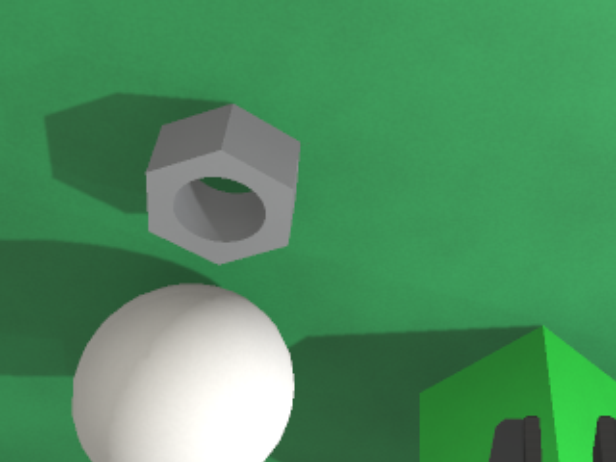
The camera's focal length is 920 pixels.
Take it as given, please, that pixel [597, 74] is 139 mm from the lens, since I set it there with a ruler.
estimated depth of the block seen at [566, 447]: 166 mm
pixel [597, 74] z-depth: 139 mm
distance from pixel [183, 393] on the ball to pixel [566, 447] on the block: 68 mm
